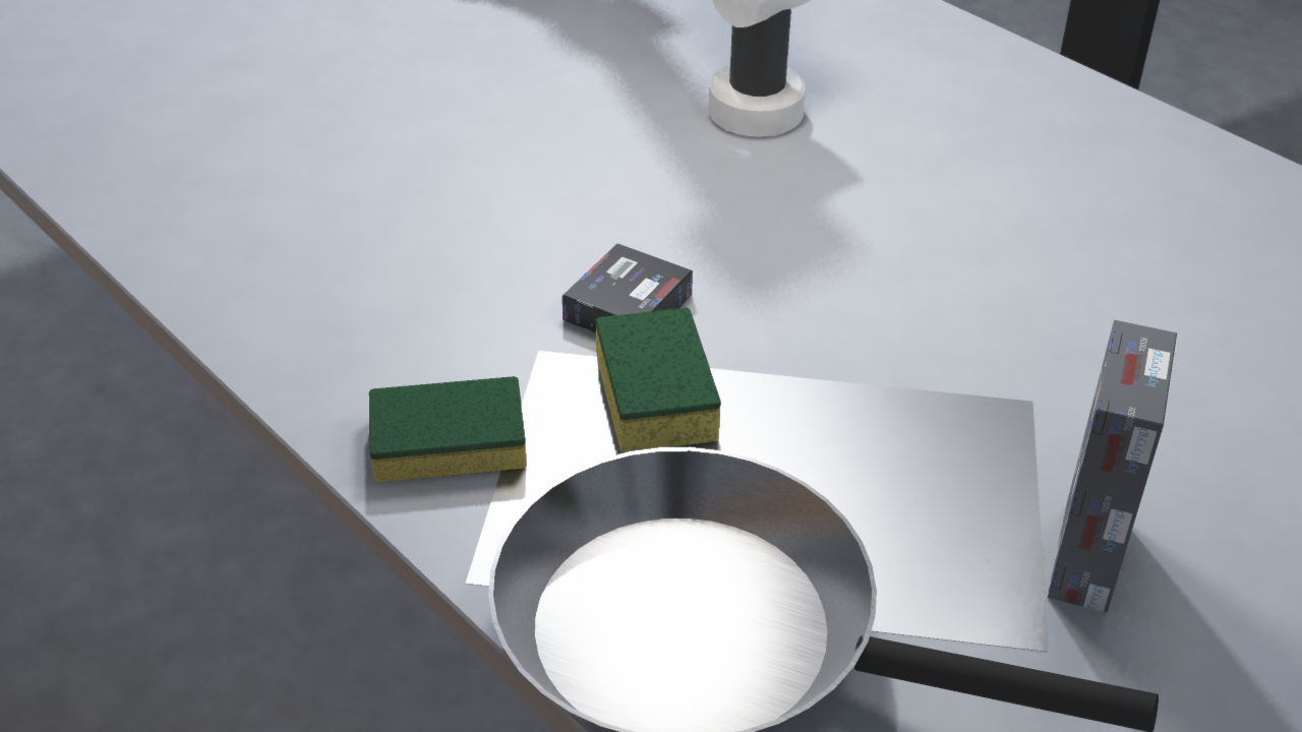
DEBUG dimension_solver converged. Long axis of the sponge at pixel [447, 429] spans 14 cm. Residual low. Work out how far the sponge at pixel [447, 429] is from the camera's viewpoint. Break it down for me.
Physical size = 14.0 cm (as stated)
Opposite edges: (369, 436), (523, 421)
Size in pixels = √((523 - 369)² + (436 - 421)²) = 155 px
Focal length ≈ 1560 px
Distance = focal length × physical size / size in pixels = 1560 × 14.0 / 155 = 140.9 cm
